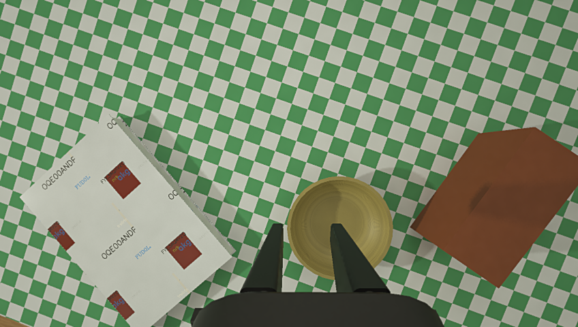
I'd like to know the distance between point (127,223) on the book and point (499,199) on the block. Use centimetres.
30.5
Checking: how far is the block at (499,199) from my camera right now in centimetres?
19.5
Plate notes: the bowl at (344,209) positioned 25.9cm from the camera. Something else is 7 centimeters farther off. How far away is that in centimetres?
32.9
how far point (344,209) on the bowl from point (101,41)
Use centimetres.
28.4
